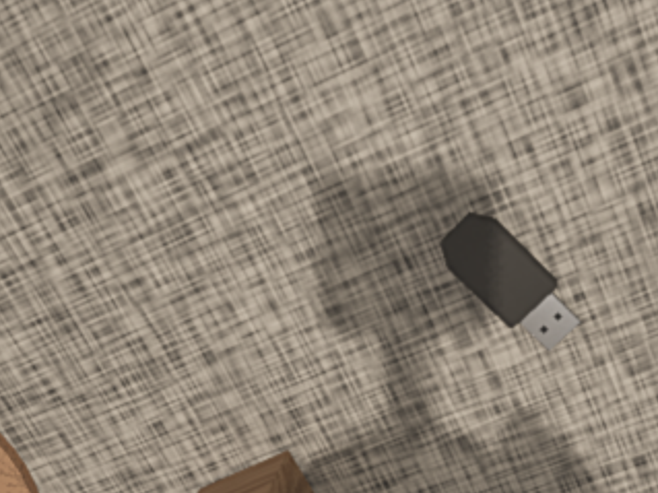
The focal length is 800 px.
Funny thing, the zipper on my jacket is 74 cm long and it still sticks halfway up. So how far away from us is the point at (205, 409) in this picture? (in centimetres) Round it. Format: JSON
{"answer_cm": 24}

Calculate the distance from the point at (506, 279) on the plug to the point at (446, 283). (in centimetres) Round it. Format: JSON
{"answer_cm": 2}

